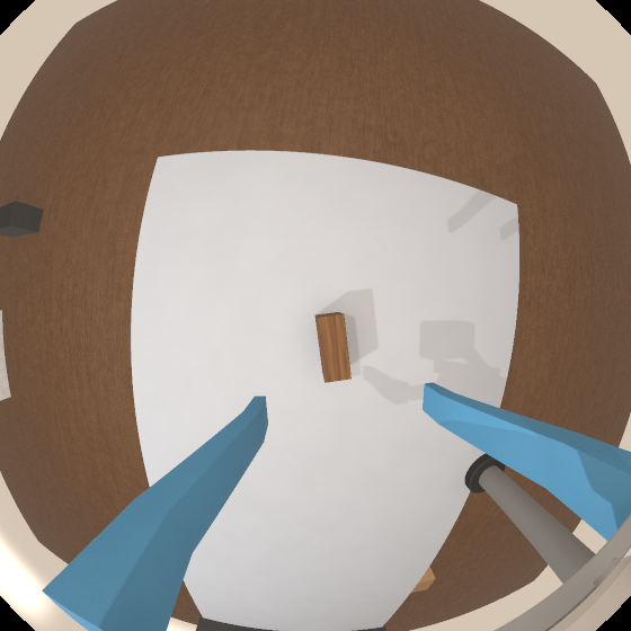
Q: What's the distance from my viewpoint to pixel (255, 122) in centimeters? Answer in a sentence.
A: It's 118.8 centimetres away.
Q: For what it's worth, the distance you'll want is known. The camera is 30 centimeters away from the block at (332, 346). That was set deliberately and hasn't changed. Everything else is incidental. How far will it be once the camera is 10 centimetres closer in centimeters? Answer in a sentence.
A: Going by the figure you gave, it's 20 centimetres.
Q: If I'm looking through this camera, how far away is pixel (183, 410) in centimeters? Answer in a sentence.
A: That's 35 centimetres.
